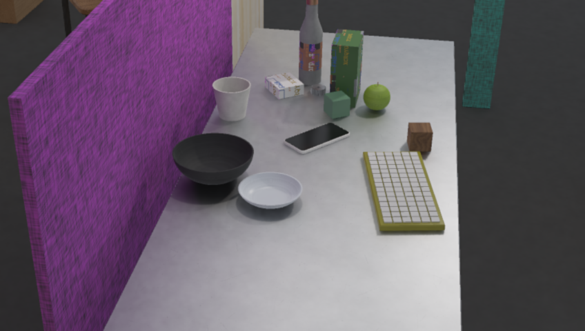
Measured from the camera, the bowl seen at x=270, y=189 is 1.89 m away.
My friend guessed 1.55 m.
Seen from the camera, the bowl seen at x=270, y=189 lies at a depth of 1.89 m.
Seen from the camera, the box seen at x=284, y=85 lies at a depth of 2.28 m.
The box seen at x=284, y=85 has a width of 0.09 m.
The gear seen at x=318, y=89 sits 2.3 m from the camera.
